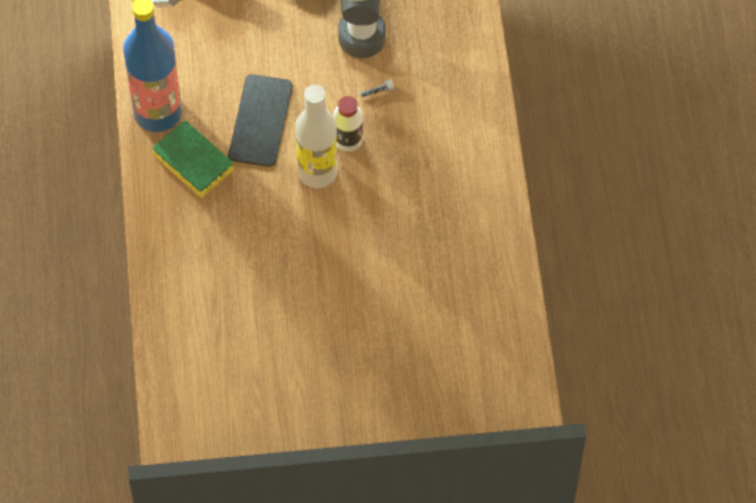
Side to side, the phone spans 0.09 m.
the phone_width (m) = 0.09
